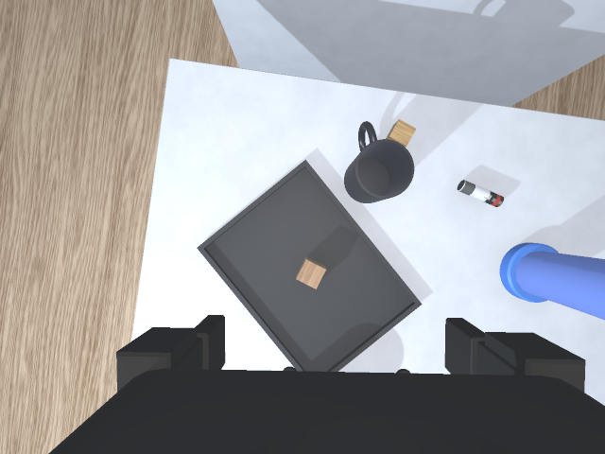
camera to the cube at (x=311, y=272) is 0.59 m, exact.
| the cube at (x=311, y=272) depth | 0.59 m |
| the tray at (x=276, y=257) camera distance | 0.63 m |
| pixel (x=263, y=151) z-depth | 0.64 m |
